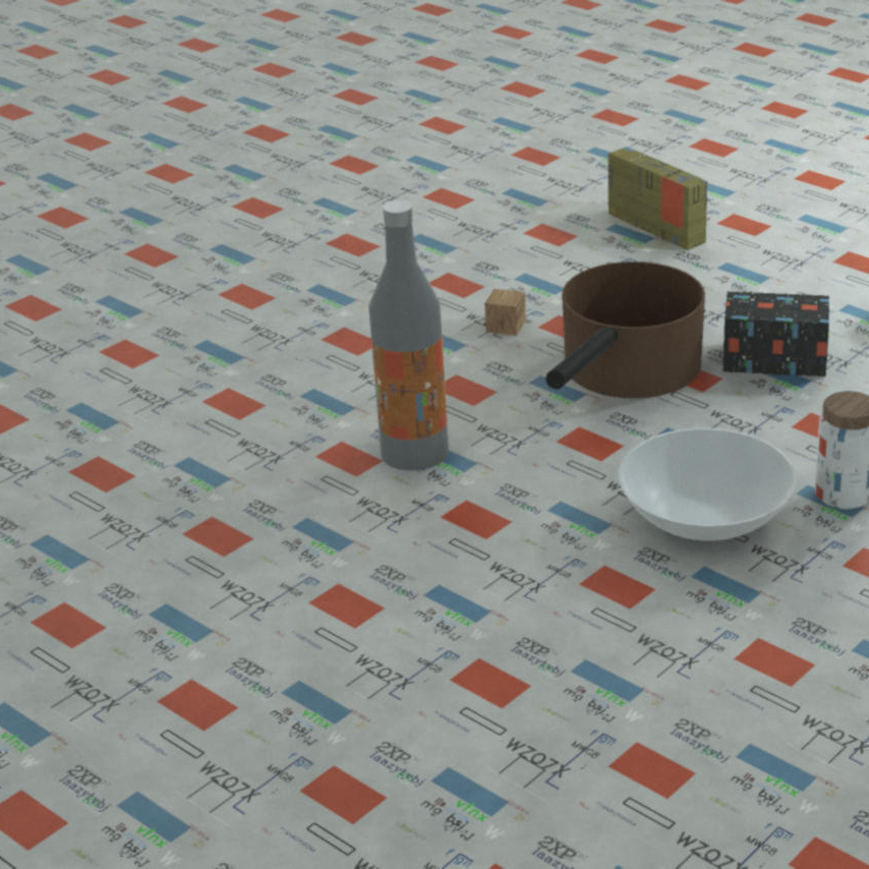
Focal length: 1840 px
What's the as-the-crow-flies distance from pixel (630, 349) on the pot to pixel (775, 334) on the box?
Around 0.18 m.
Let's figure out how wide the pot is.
Around 0.16 m.
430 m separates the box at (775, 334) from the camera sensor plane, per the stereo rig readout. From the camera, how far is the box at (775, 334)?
430 m can't be right. It looks like about 2.17 m.
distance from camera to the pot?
Around 2.12 m.
